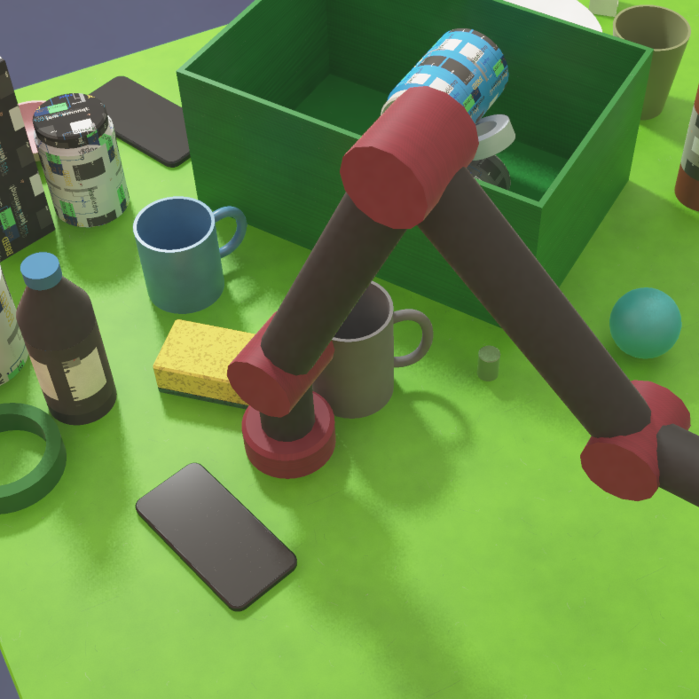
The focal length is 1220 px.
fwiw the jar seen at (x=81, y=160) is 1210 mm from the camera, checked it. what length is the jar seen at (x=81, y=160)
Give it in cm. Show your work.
Distance from the camera: about 121.0 cm, as given
Edge pixels: (63, 94), (96, 225)
Apparent size = sqrt((96 - 63)^2 + (225 - 94)^2) = 135 px
Real size = distance from the camera * apparent size / focal length = 121.0 * 135 / 1220 = 13.4 cm
